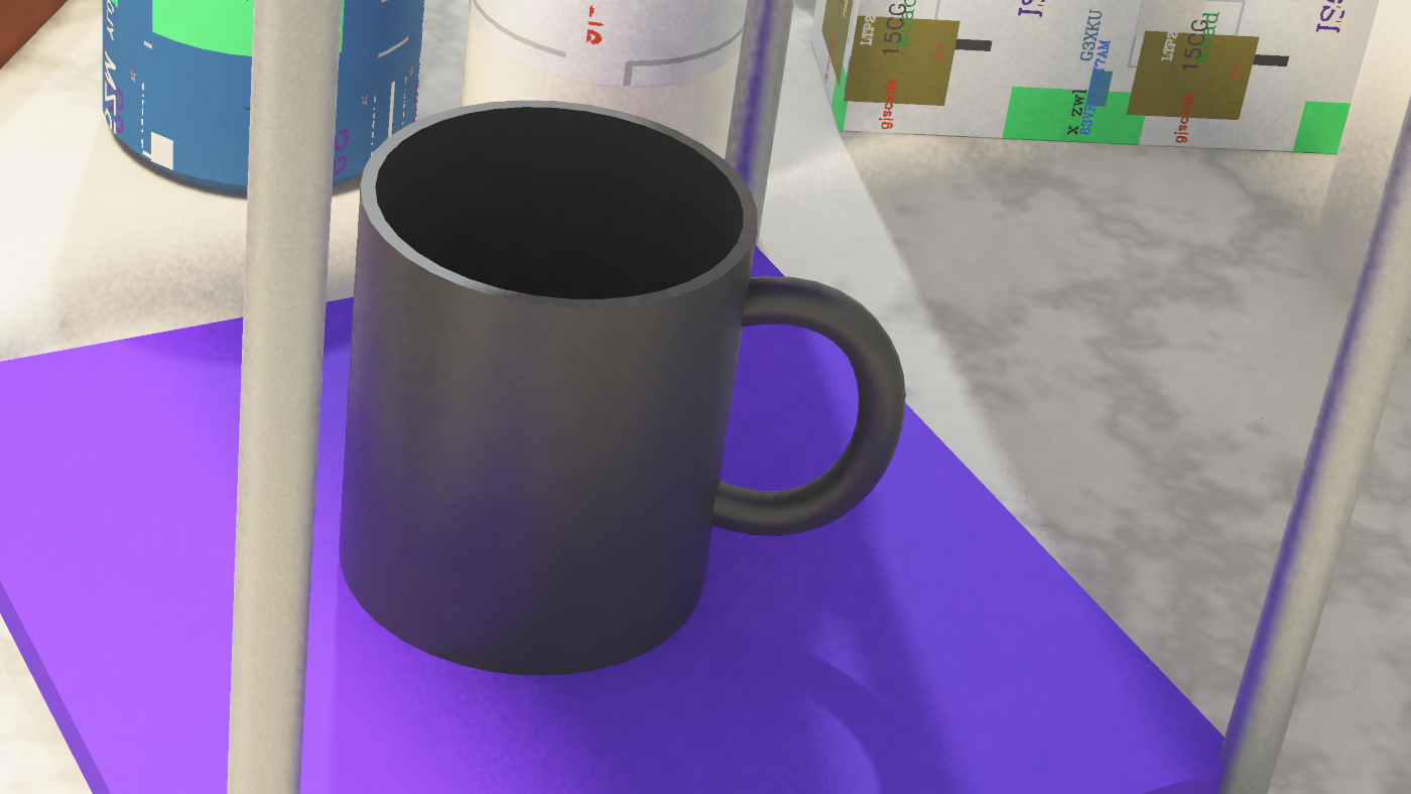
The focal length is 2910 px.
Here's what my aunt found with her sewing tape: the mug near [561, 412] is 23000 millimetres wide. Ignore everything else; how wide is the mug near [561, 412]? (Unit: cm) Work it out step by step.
23000 millimetres can't be right, so I'll go by the picture.
Depth ≈ 60.7 cm
Edge pixels: (348, 376), (904, 409)
Apparent size = √((904 - 348)² + (409 - 376)²) = 557 px
Actual size = depth · apparent size / focal length = 60.7 · 557 / 2910 = 11.6 cm
